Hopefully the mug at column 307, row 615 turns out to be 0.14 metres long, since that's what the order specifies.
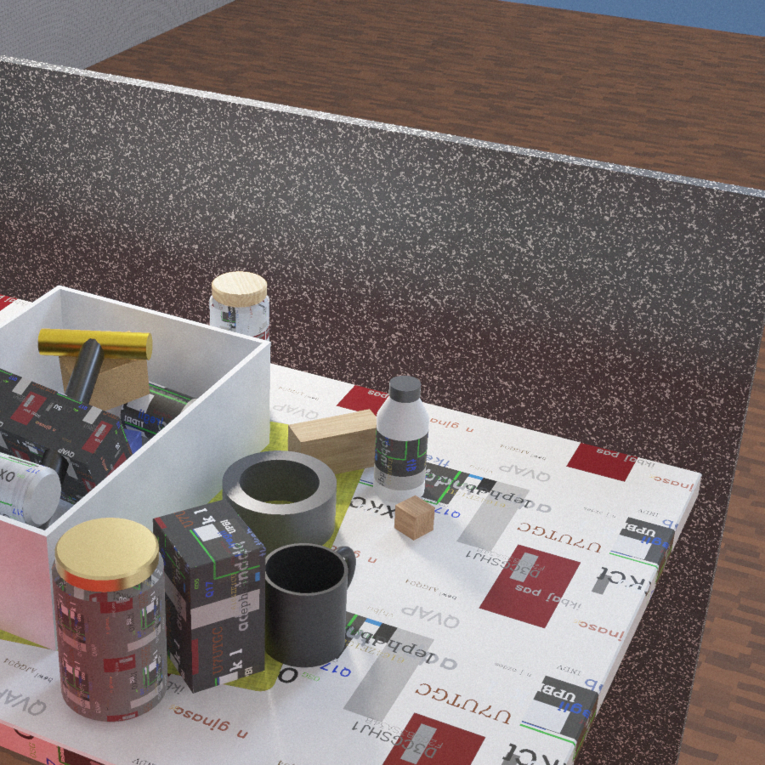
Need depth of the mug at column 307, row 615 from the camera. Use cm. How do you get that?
True size: about 10.4 cm
Edges: (309, 666), (310, 543)
Apparent size = sqrt((310 - 309)^2 + (666 - 543)^2) = 123 px
Focal length: about 1490 px
Distance from the camera = focal length * true size / apparent size = 1490 * 10.4 / 123 = 126.0 cm
